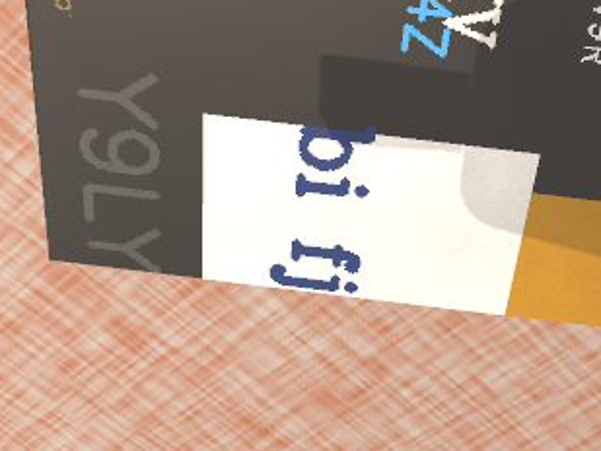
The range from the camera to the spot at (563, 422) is 34.7 centimeters.
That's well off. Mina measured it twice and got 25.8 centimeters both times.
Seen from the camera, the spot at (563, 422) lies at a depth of 25.8 centimeters.
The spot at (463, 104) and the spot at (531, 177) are 1.5 centimeters apart.
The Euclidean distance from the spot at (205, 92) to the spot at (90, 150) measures 2 centimeters.
